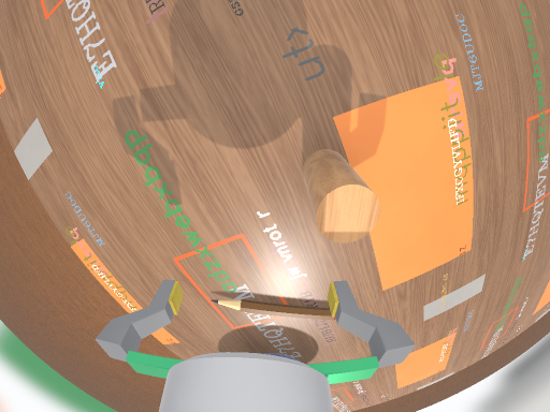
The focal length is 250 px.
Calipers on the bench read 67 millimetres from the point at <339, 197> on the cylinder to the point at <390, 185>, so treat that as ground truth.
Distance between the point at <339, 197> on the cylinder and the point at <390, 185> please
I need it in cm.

6.7 cm

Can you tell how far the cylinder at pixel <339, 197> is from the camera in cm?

8.4 cm

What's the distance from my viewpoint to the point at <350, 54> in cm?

10.2 cm

